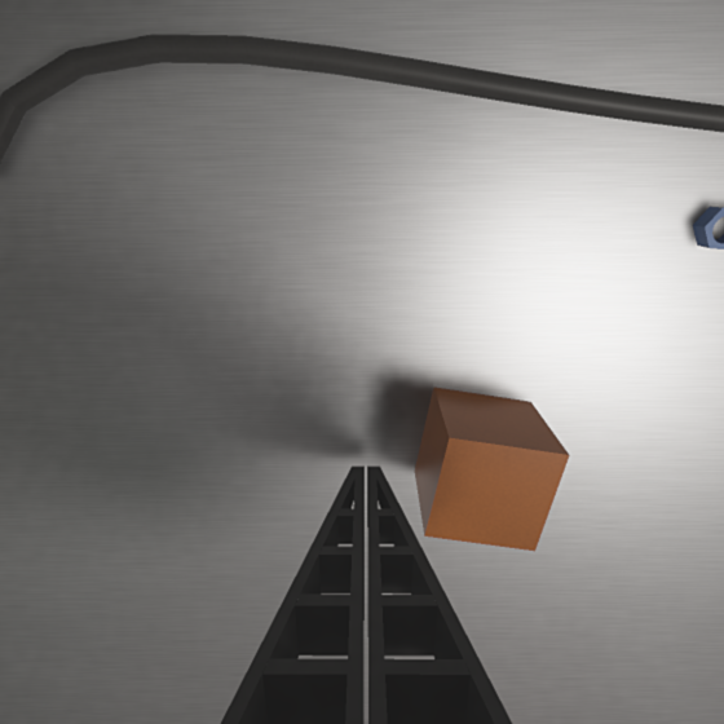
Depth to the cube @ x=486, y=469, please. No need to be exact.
11 centimetres.

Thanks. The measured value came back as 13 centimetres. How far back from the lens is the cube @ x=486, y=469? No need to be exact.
13 centimetres.

